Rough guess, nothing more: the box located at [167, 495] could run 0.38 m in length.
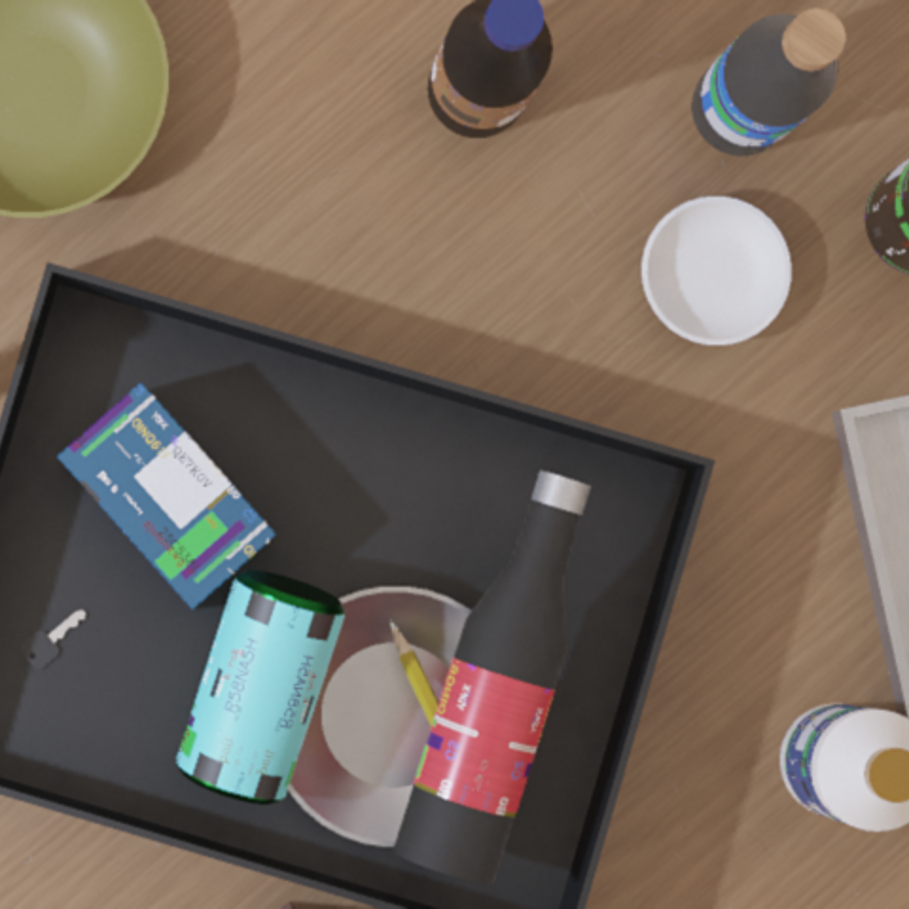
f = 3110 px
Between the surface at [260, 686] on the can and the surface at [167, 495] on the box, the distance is 0.12 m.
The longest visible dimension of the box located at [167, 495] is 0.12 m.
